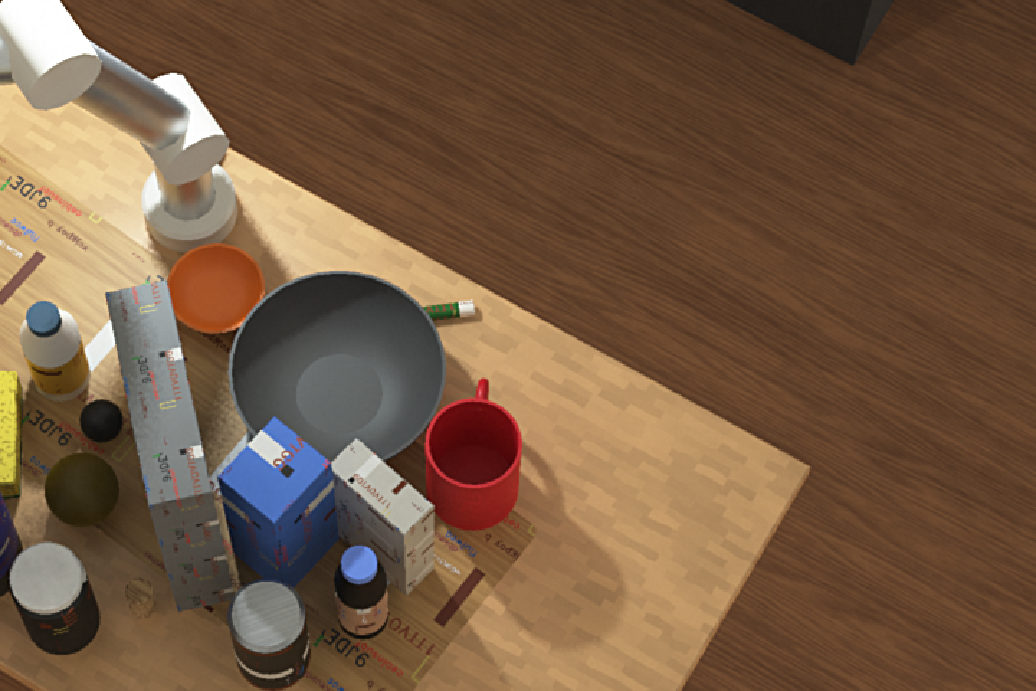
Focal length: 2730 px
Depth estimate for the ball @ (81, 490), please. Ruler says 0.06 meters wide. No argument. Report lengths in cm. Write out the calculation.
Actual size = 6.0 cm (given)
Edge pixels: (45, 489), (118, 489)
Size in the image = 118 - 45 = 73 px
Distance from the camera = focal length * actual size / size in the image = 2730 * 6.0 / 73 = 224.4 cm
